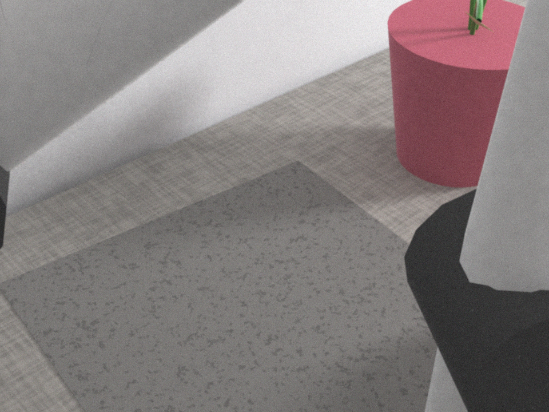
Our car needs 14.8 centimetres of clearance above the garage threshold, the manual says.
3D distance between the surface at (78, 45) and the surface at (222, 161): 47.4 centimetres
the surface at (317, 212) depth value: 65.5 centimetres
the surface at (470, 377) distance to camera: 30.9 centimetres
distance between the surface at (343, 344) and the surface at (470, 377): 23.9 centimetres
